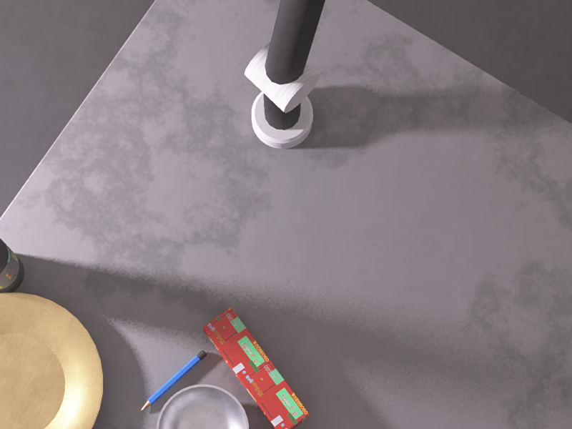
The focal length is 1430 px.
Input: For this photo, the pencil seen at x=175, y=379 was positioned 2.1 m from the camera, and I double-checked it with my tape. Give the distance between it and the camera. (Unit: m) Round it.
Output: 2.1 m
